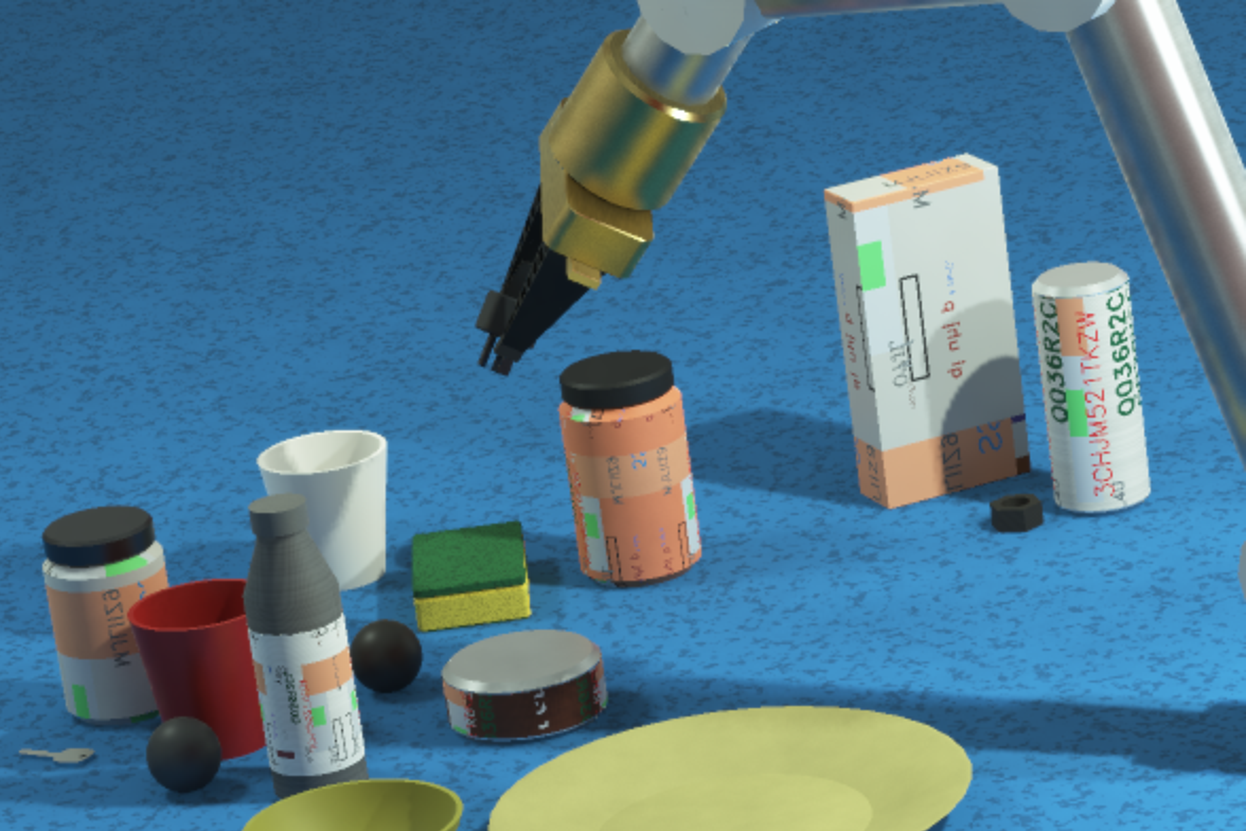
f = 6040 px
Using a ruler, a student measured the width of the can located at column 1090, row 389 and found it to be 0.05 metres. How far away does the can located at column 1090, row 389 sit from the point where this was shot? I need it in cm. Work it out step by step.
Physical span = 5.0 cm (given)
Endpoints: (1042, 394), (1139, 384)
Span in pixels = √((1139 − 1042)² + (394 − 384)²) = 98 px
Depth = focal length × physical span / span in pixels = 6040 × 5.0 / 98 = 308.2 cm
